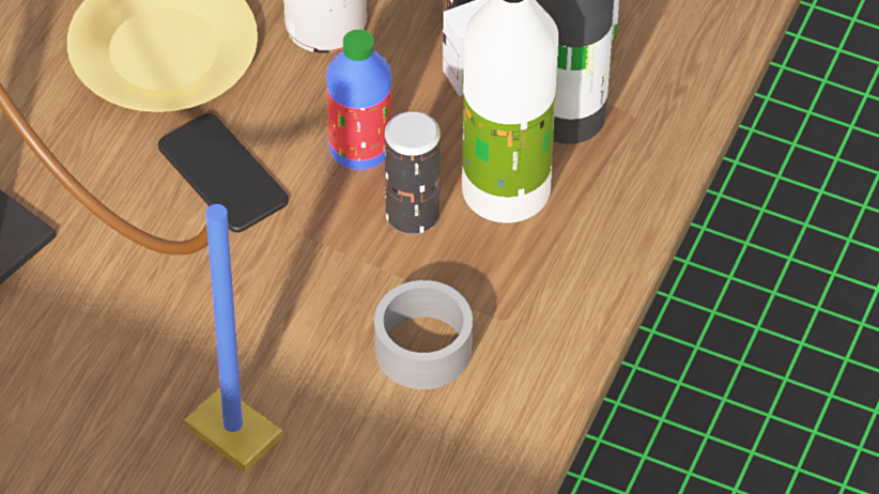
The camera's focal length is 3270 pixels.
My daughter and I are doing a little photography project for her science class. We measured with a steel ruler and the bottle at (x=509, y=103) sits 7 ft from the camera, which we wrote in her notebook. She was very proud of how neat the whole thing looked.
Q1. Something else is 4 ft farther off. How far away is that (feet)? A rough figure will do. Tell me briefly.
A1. That comes to 11 ft.

